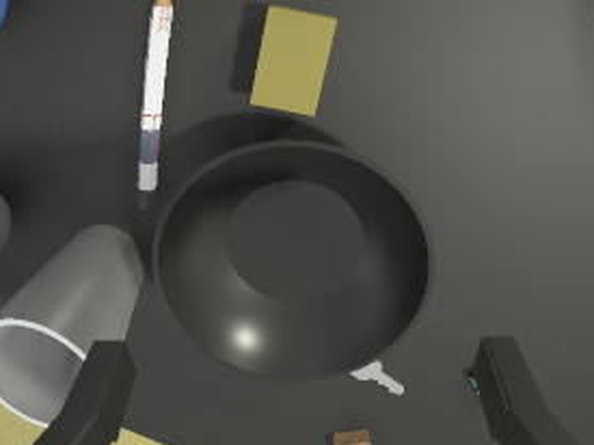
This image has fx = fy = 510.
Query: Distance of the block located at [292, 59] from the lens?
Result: 20.3 cm
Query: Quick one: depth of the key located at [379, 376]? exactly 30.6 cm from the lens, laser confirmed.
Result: 30.6 cm
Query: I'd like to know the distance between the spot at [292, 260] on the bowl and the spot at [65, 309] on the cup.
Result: 12.2 cm
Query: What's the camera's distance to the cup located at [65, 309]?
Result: 18.8 cm
